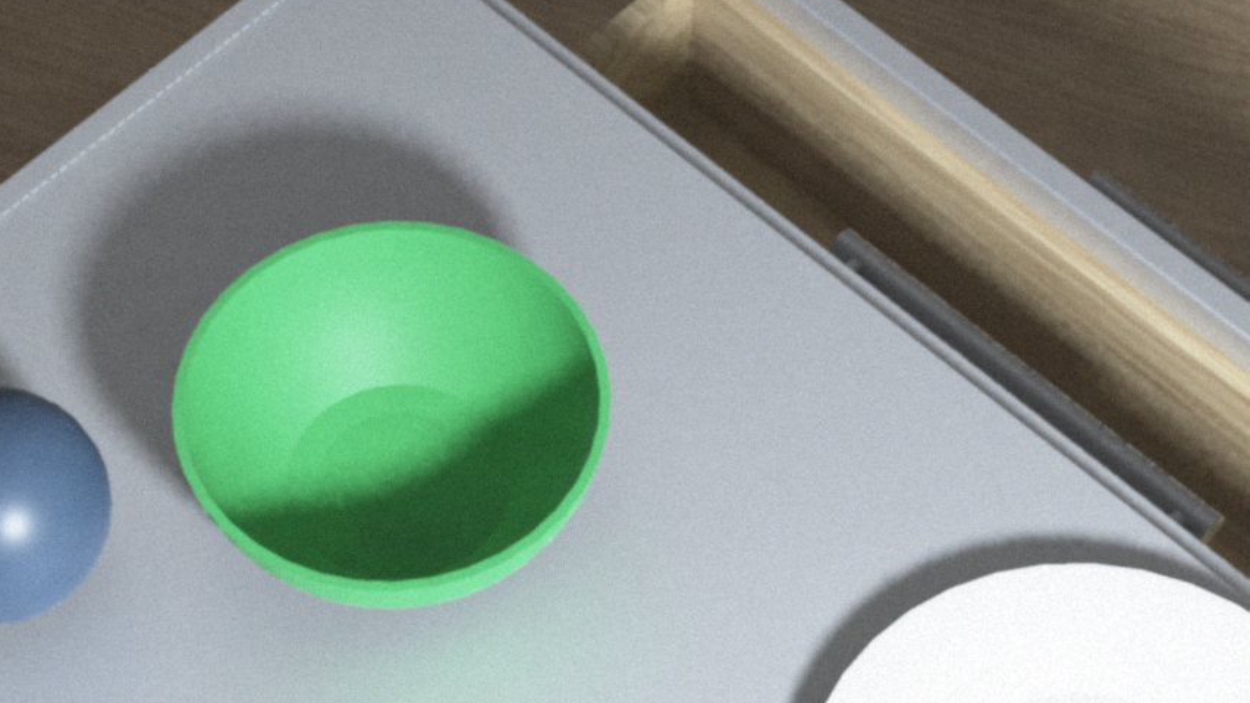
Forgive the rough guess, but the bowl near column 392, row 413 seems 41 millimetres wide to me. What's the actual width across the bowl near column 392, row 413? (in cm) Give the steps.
Depth ≈ 107.9 cm
Edge pixels: (202, 317), (577, 505)
Size in the image = √((577 − 202)² + (505 − 317)²) = 419 px
Focal length ≈ 3840 px
Real size = depth × size in the image / focal length = 107.9 × 419 / 3840 = 11.8 cm
